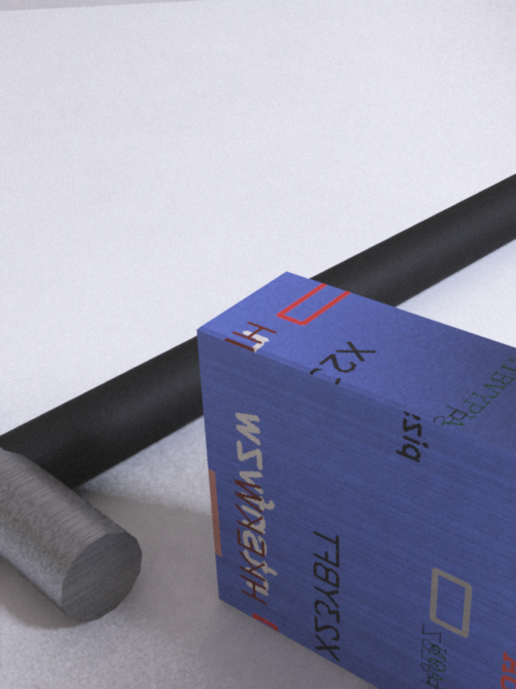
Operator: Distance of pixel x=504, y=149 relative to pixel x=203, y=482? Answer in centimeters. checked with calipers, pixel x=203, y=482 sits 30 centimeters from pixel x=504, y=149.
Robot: 30 centimeters.
